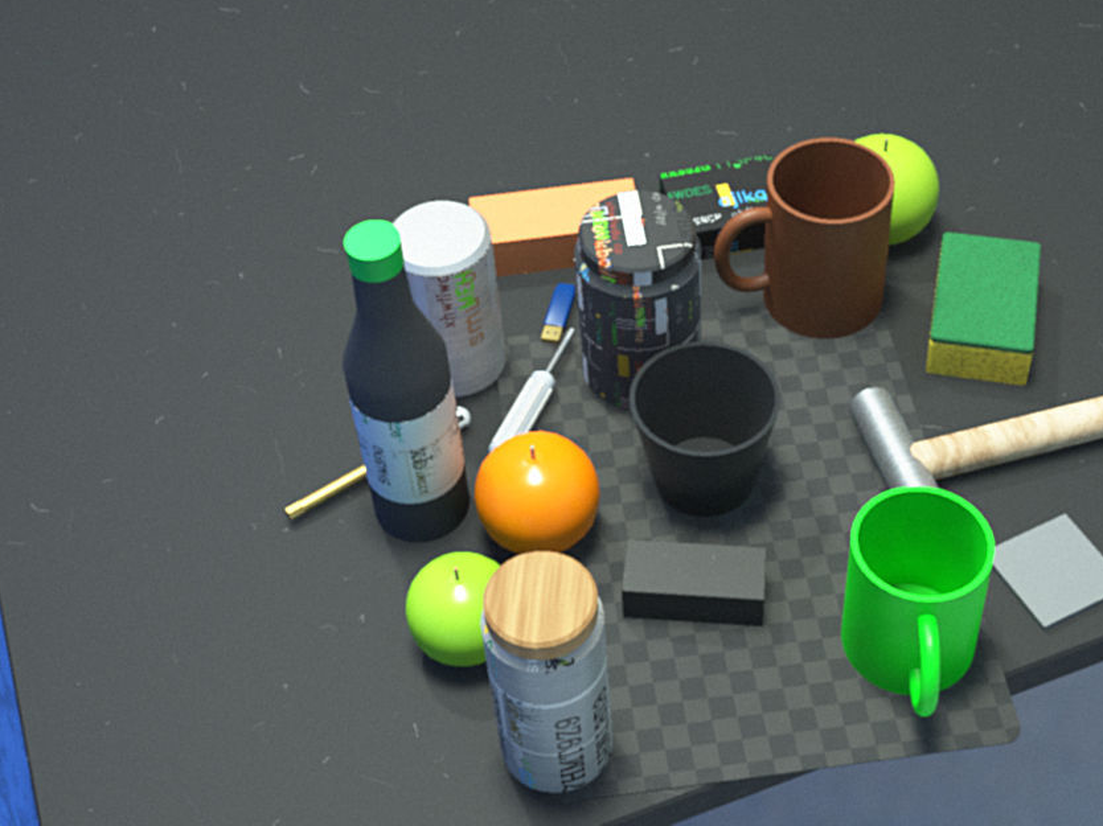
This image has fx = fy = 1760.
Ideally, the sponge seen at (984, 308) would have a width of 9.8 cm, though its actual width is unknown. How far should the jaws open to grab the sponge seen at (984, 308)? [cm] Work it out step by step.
Distance from the camera: about 114.0 cm
Endpoints: (934, 302), (1035, 314)
Size in the image = sqrt((1035 - 934)^2 + (314 - 302)^2) = 102 px
Physical size = distance from the camera * size in the image / focal length = 114.0 * 102 / 1760 = 6.6 cm
